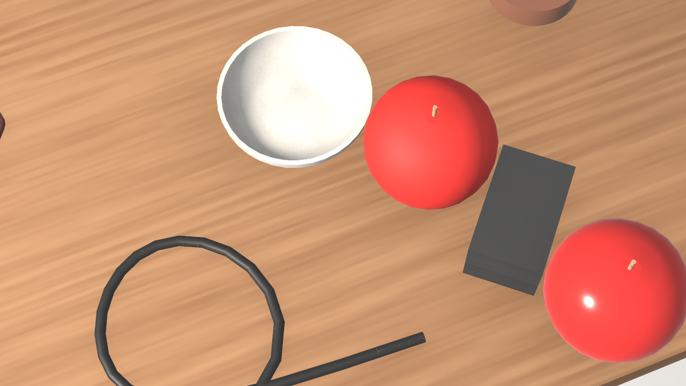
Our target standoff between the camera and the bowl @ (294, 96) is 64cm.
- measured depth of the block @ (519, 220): 73.4cm.
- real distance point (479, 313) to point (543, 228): 6.7cm.
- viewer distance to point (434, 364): 74.2cm.
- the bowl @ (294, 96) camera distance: 80.8cm.
